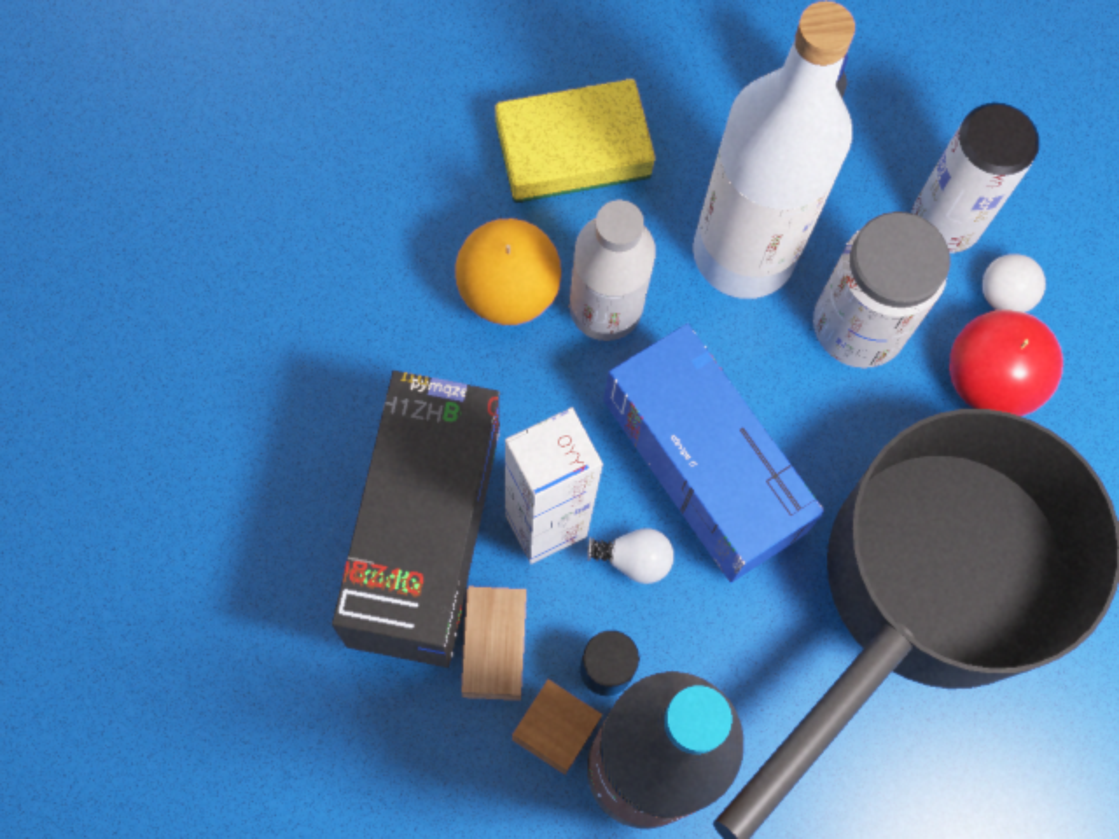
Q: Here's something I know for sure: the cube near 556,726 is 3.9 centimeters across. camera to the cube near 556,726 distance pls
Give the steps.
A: Real size ≈ 3.9 cm (given)
Opposite edges: (528, 709), (583, 744)
Size in the image = √((583 - 528)² + (744 - 709)²) = 65 px
Focal length ≈ 1530 px
Distance from the camera = focal length × real size / size in the image = 1530 × 3.9 / 65 = 91.8 cm
